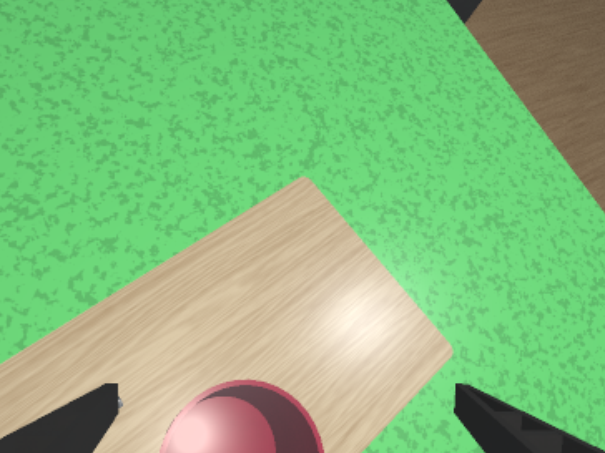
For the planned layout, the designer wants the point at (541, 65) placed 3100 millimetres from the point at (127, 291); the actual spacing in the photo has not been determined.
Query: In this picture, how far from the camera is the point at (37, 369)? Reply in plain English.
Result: 300 millimetres.
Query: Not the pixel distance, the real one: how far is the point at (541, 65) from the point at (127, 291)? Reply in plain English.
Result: Somewhere around 2418 millimetres.
